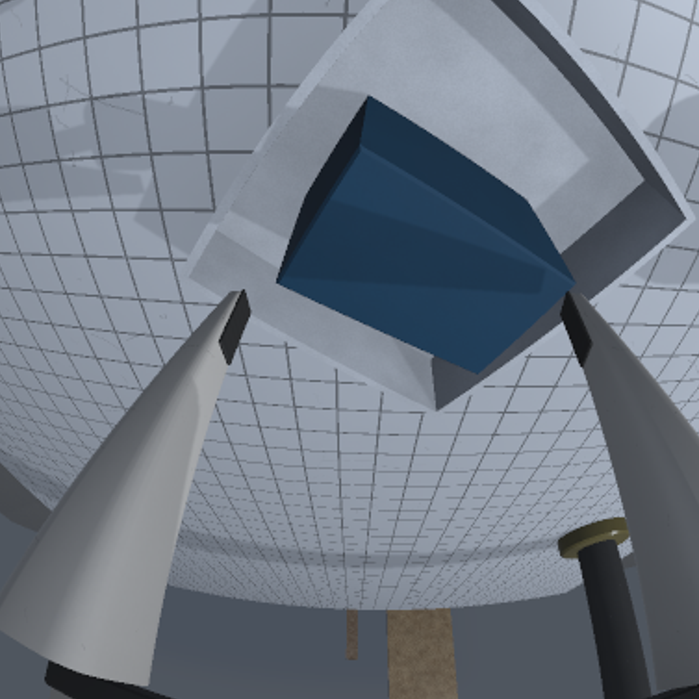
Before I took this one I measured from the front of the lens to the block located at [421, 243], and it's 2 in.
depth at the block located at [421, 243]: 2 in.
